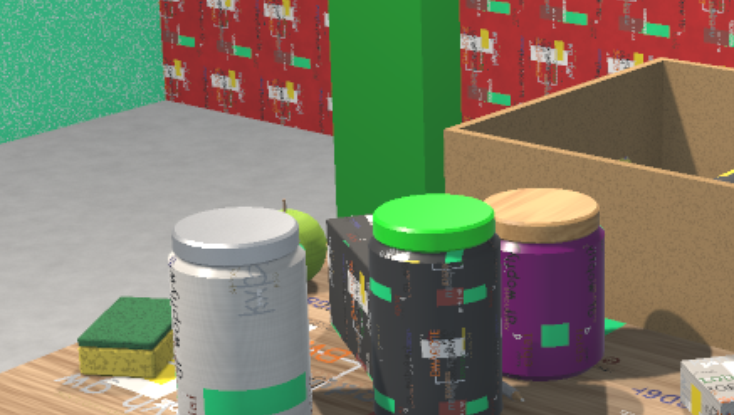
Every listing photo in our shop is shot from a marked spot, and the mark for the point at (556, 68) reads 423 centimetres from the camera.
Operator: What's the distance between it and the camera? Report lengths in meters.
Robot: 4.23m.
